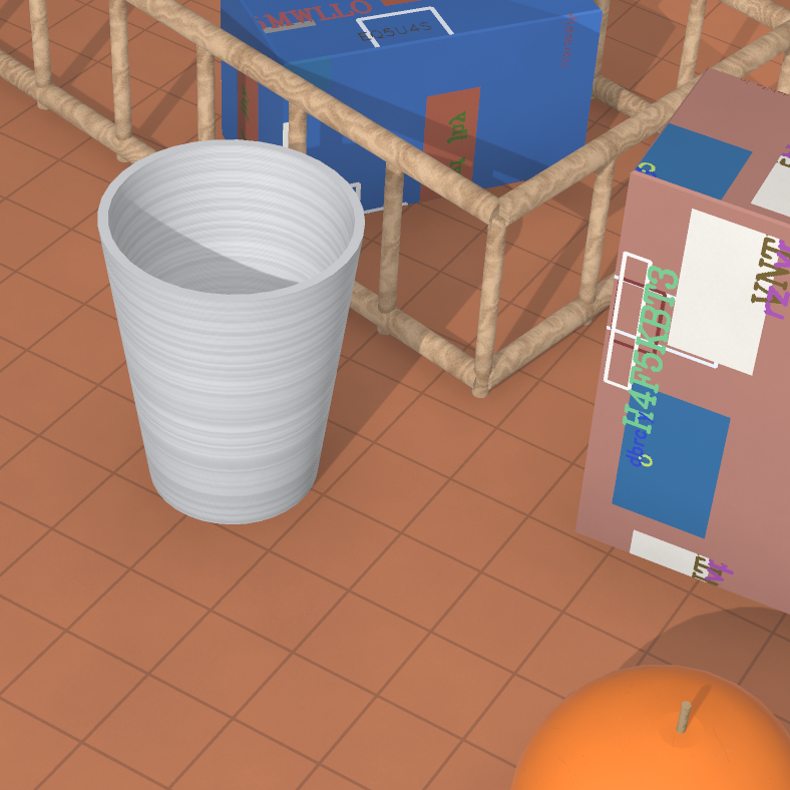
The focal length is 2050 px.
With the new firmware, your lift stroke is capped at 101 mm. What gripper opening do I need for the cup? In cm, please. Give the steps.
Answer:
Distance ≈ 62.3 cm
Edge pixels: (124, 353), (349, 305)
Apparent span = sqrt((349 - 124)^2 + (353 - 305)^2) = 230 px
Real span = distance * apparent span / focal length = 62.3 * 230 / 2050 = 7.0 cm
